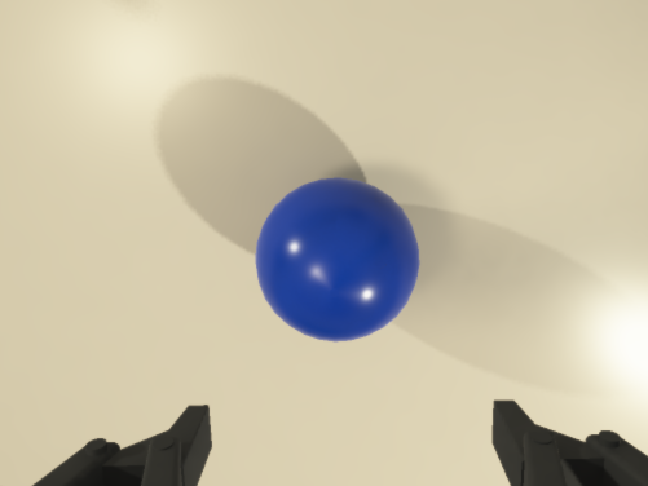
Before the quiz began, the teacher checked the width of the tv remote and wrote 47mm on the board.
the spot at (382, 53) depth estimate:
246mm
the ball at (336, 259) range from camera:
209mm
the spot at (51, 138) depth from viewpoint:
267mm
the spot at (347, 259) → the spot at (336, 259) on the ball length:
4mm
